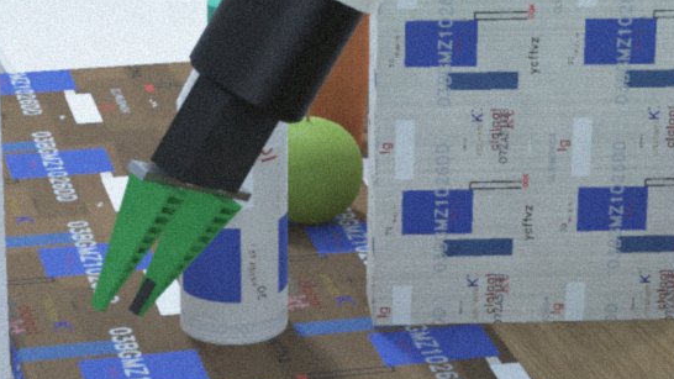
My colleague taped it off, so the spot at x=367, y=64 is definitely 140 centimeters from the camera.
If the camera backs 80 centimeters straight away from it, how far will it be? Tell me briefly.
That would be 220 centimeters.
